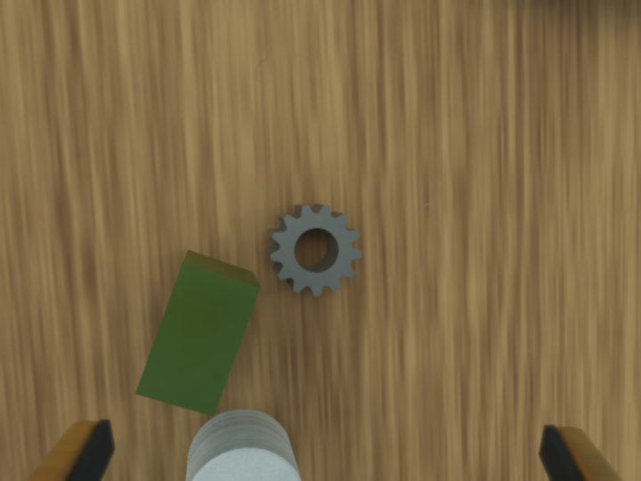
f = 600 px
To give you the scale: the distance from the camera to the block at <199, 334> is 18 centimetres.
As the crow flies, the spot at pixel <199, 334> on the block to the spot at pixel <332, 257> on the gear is 5 centimetres.
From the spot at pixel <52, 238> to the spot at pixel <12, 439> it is 7 centimetres.
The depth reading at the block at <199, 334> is 18 centimetres.
